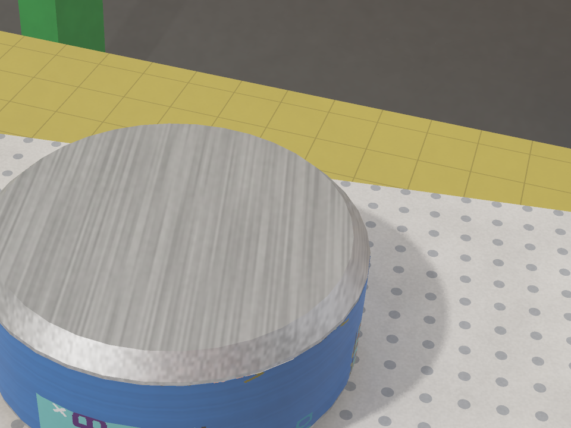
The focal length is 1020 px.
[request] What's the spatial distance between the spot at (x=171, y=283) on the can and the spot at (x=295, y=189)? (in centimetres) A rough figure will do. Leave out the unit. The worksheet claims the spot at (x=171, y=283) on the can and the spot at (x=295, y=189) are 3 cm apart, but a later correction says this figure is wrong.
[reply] 4
